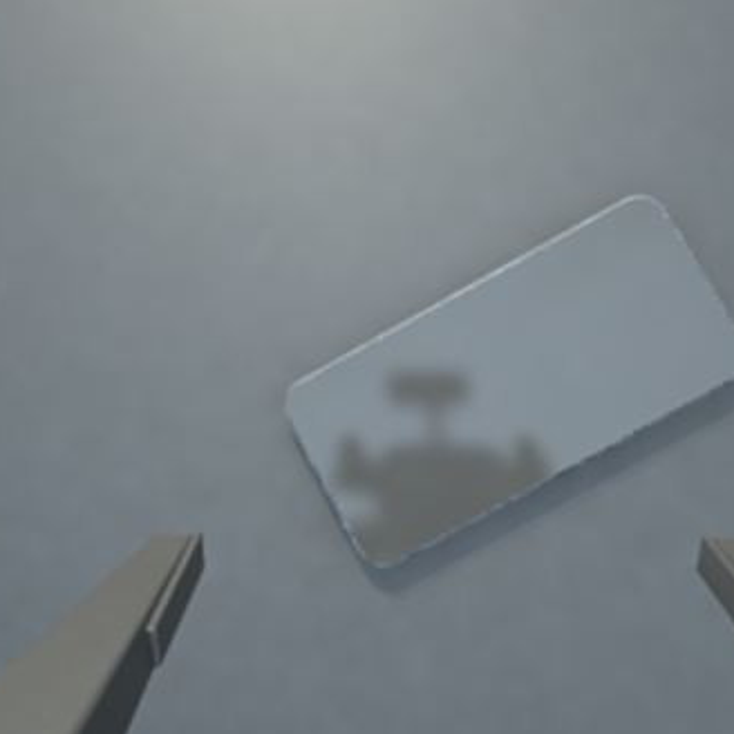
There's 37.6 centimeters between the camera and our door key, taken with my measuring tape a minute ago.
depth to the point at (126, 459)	23.4 centimeters
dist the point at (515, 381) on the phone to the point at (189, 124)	15.1 centimeters
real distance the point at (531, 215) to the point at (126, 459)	16.9 centimeters
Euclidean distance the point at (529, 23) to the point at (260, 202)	11.6 centimeters
